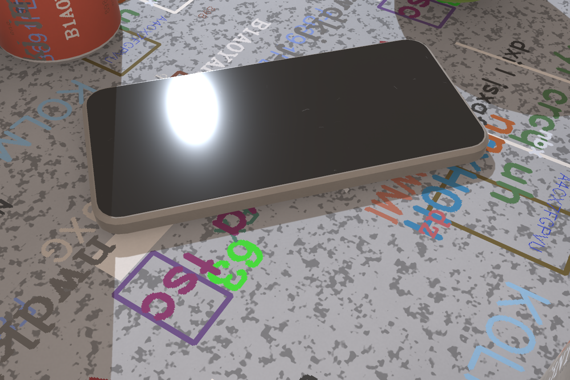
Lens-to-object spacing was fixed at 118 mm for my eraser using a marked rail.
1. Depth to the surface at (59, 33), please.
247 mm
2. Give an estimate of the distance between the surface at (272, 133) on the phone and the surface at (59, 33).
97 mm
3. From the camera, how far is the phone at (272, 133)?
224 mm
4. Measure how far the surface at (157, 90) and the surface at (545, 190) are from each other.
147 mm
